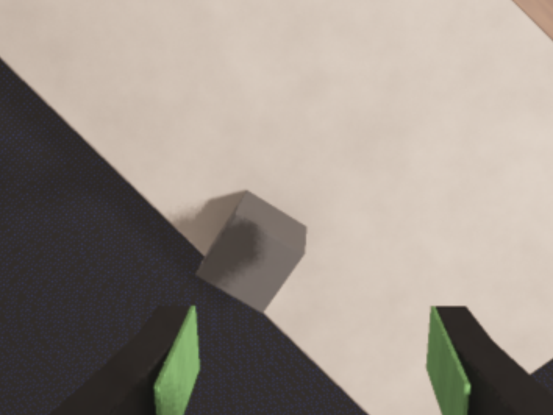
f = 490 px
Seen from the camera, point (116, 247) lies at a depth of 118 cm.
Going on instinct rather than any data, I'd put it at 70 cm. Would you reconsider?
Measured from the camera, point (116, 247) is 118 cm away.
